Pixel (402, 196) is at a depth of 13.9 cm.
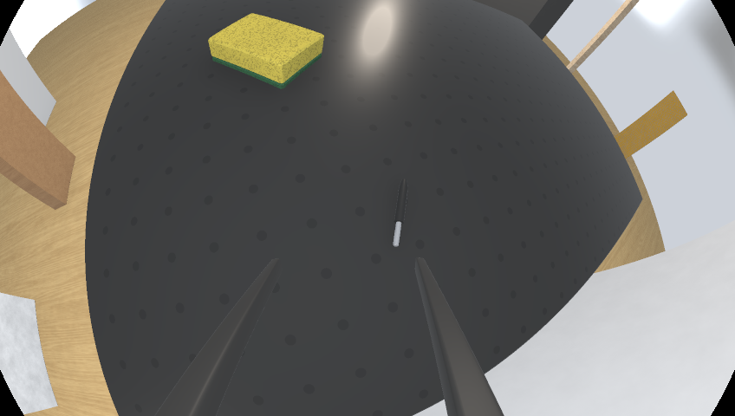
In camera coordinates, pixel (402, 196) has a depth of 13.9 cm.
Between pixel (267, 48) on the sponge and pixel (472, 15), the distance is 37.5 cm.
